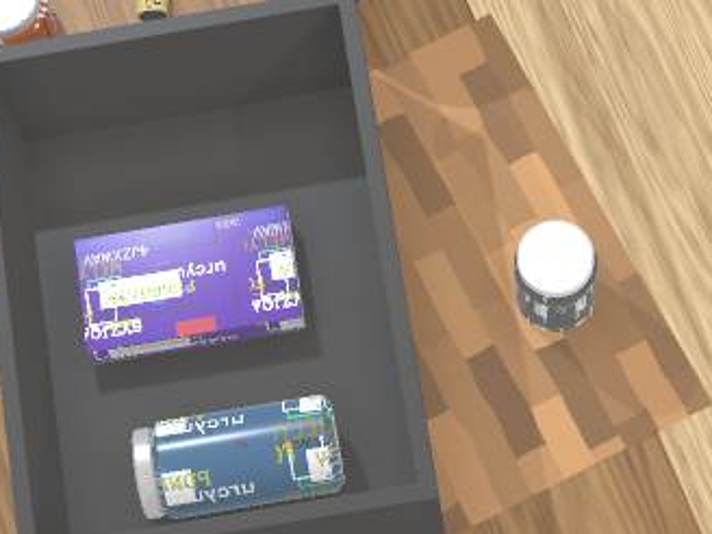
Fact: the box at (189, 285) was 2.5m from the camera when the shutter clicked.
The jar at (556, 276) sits 2.39m from the camera.
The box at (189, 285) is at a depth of 2.5m.
